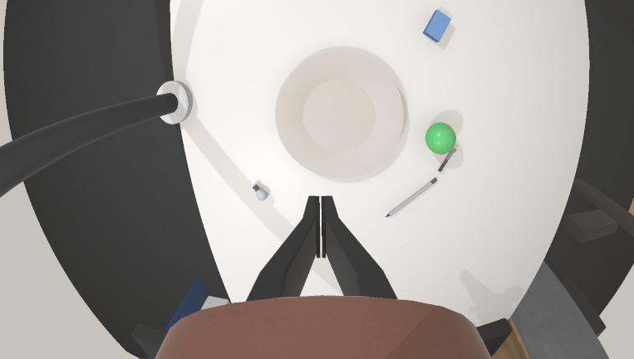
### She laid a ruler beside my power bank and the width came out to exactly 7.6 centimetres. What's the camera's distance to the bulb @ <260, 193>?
about 48.3 centimetres

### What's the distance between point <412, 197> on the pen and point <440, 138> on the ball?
about 14 centimetres

